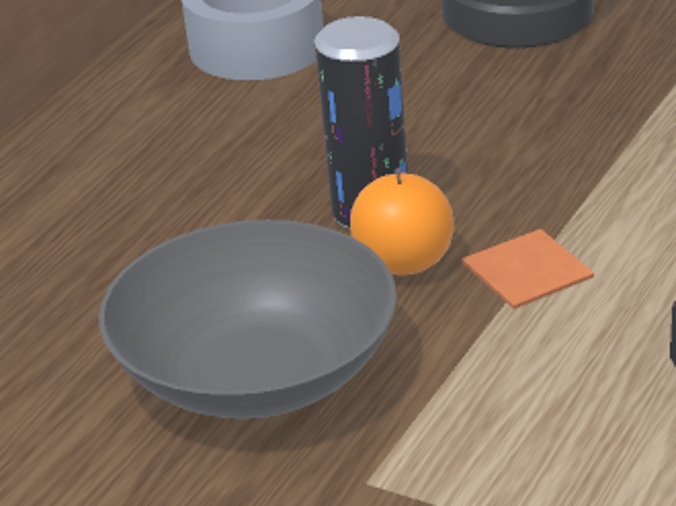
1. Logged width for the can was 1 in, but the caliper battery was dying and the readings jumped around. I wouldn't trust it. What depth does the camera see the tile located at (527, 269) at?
Depth: 42.8 in.
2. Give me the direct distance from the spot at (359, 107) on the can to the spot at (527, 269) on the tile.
Roughly 5.8 in.
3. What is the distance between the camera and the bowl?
The depth is 41.1 in.
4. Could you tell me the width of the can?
Somewhere near 2 in.
